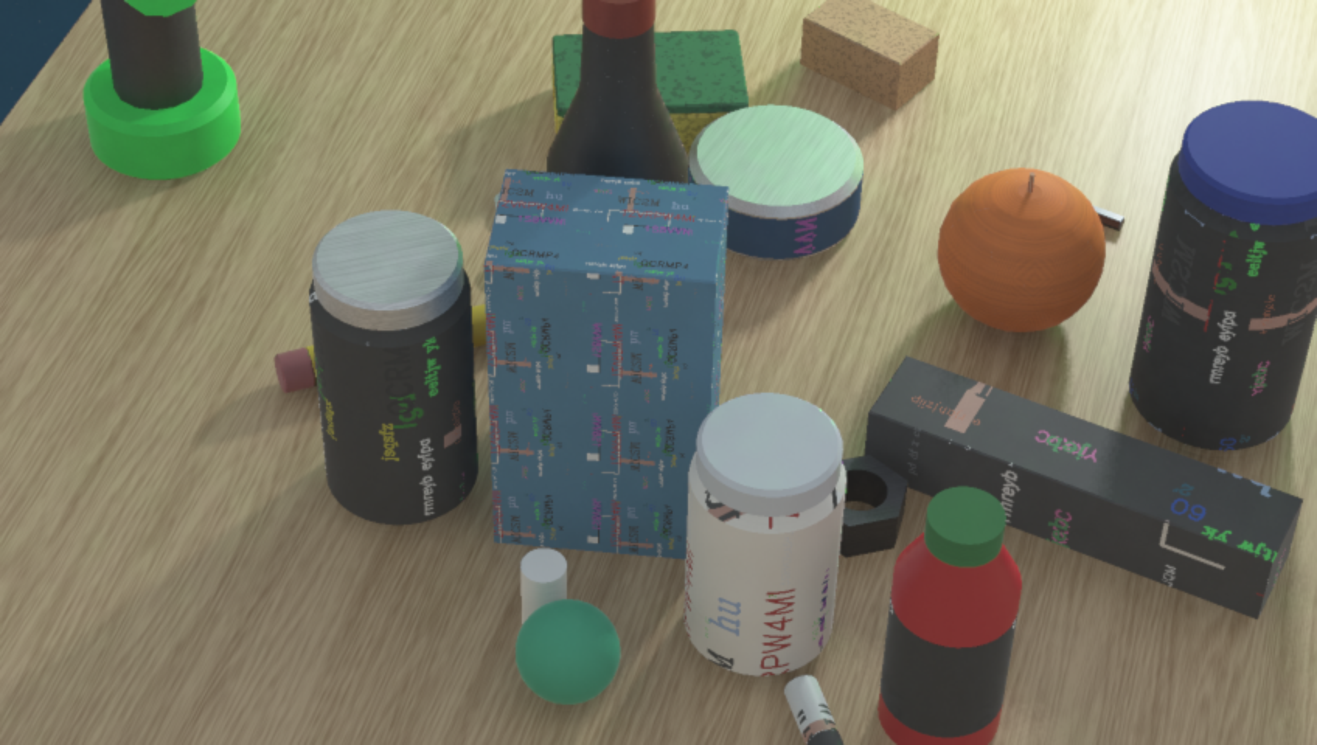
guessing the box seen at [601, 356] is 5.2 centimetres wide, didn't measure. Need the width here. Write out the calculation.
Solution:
Distance from the camera ≈ 108.5 cm
Edges: (488, 359), (719, 369)
Size in pixels = √((719 - 488)² + (369 - 359)²) = 231 px
Focal length ≈ 2700 px
True size = distance from the camera · size in pixels / focal length = 108.5 · 231 / 2700 = 9.3 cm
